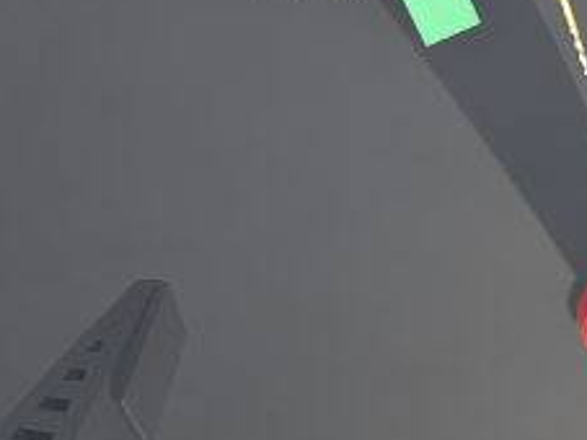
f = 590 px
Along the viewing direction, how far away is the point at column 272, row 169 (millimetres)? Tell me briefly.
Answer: About 347 mm.
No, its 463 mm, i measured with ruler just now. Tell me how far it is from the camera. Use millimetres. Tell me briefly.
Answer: From what you told me, 463 mm.
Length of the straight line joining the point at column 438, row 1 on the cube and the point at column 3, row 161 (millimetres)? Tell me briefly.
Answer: 384 mm
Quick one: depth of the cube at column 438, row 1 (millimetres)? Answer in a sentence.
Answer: It's 333 mm away.
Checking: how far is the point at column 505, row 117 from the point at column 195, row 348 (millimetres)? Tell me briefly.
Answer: 384 mm
